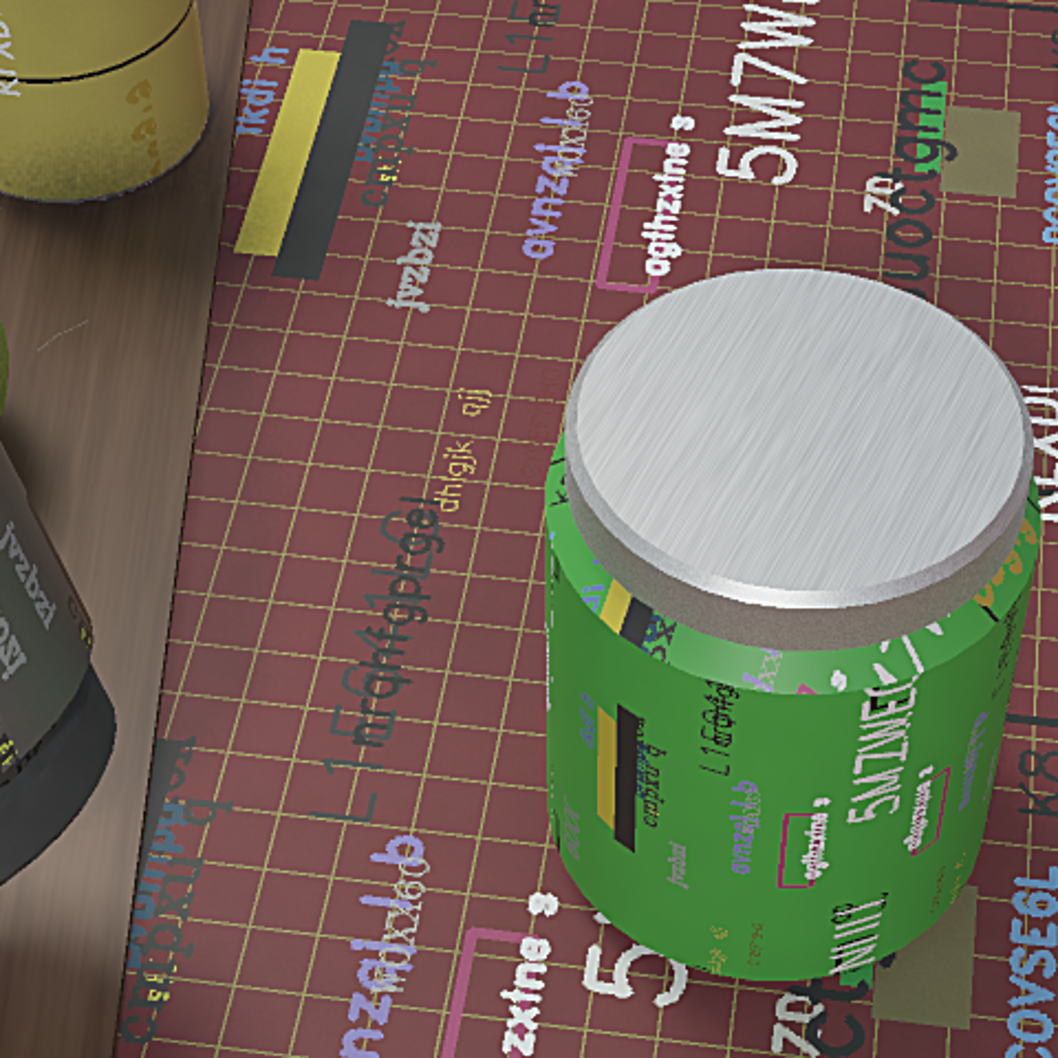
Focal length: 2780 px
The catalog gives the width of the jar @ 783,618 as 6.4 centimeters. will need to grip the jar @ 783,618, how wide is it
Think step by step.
True span = 6.4 cm (from the question)
No estimate is needed, so the answer is 6.4 cm.
